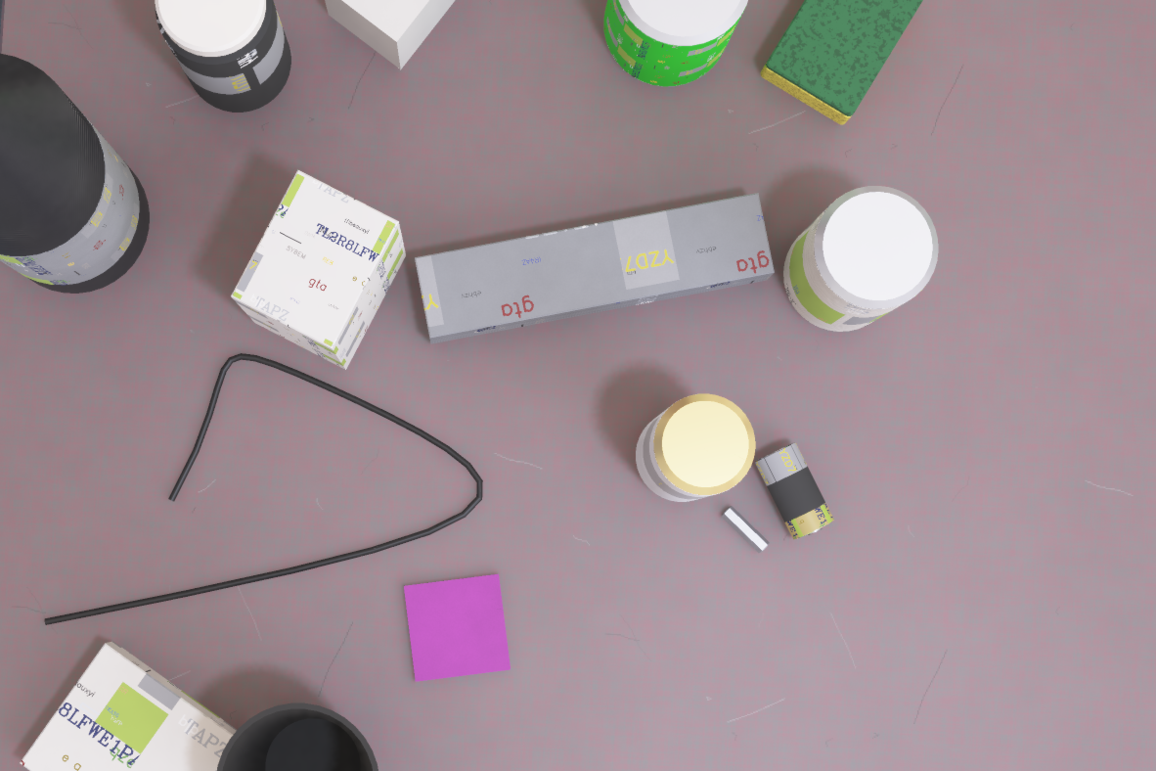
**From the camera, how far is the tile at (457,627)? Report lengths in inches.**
49.1 inches

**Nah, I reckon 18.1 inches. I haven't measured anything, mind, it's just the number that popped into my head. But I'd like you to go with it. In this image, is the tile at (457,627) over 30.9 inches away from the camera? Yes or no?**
Yes

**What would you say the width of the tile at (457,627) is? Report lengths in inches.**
2.1 inches

